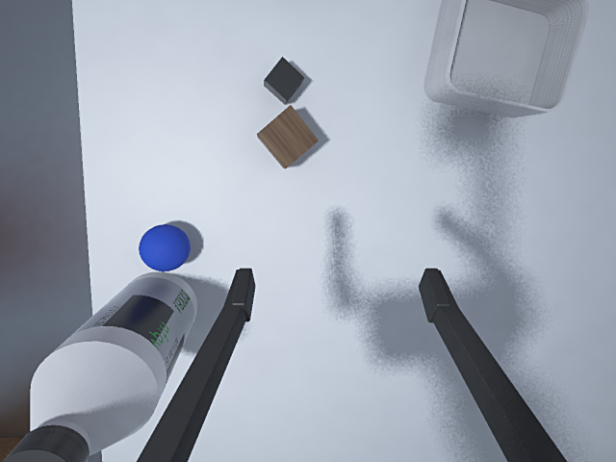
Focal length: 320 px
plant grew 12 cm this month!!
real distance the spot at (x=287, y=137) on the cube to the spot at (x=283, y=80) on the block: 5 cm
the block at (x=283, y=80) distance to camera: 25 cm
